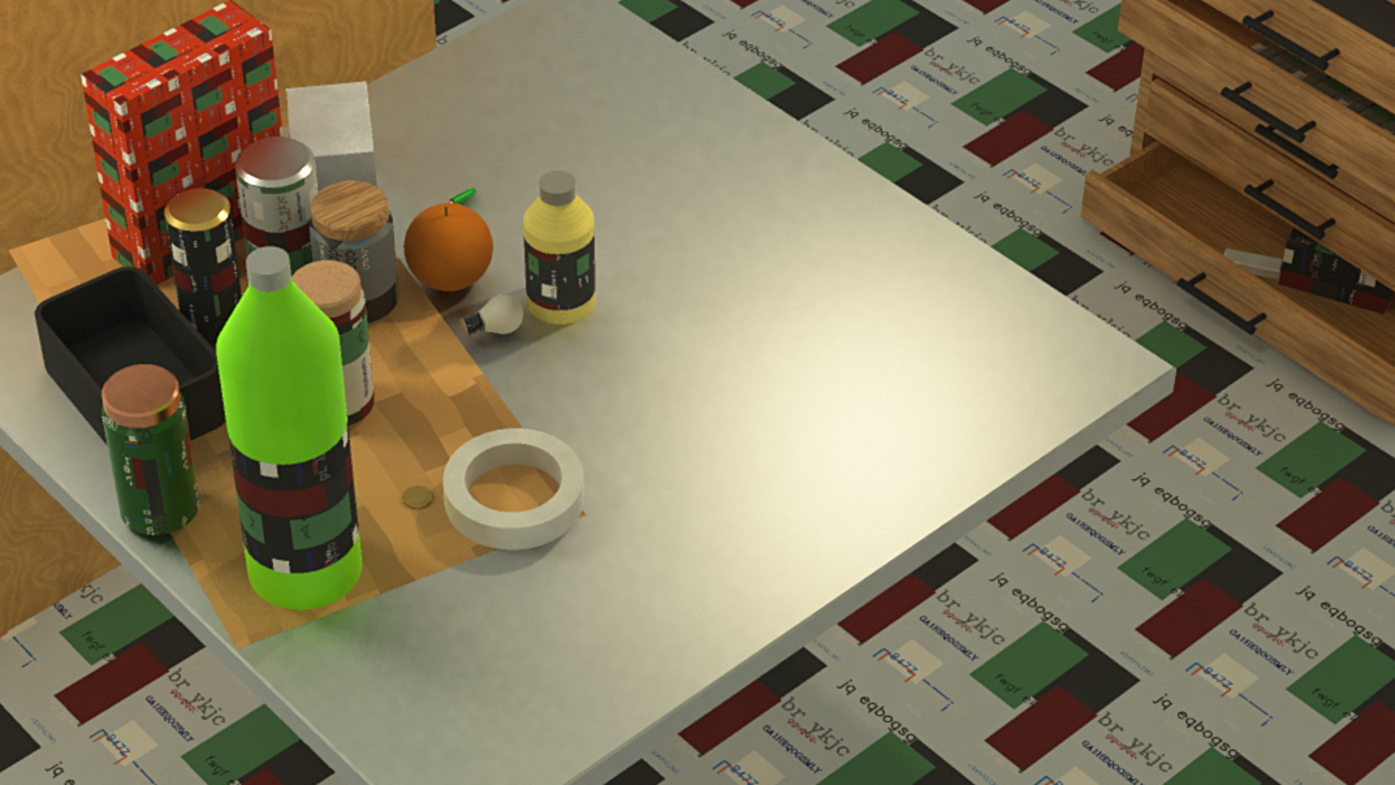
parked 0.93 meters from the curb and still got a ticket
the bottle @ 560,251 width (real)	0.06 meters
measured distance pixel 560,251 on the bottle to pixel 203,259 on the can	0.29 meters
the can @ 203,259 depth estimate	2.33 meters
